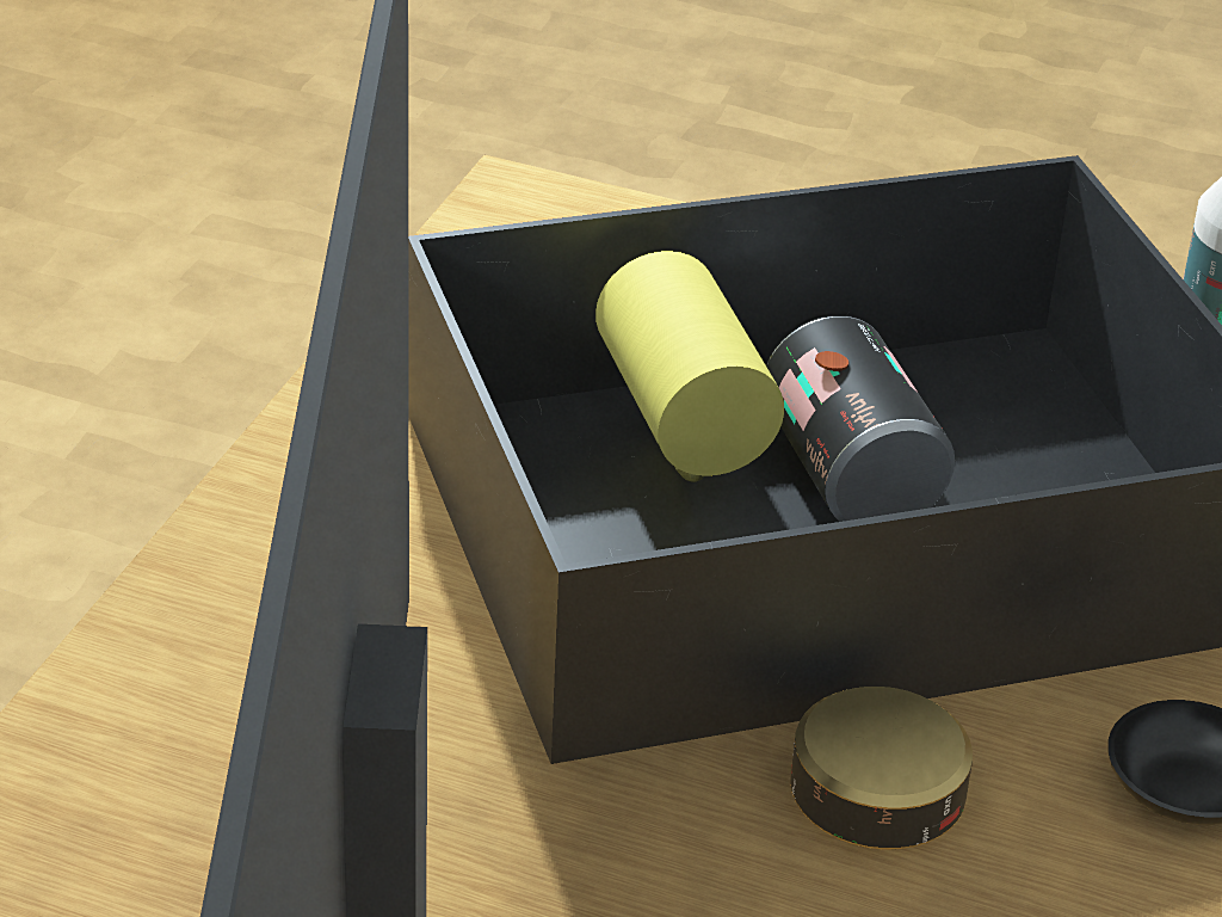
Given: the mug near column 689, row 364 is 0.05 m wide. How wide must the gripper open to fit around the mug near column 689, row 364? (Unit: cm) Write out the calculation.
Physical size ≈ 5.0 cm (from the question)
So the width is 5.0 cm.
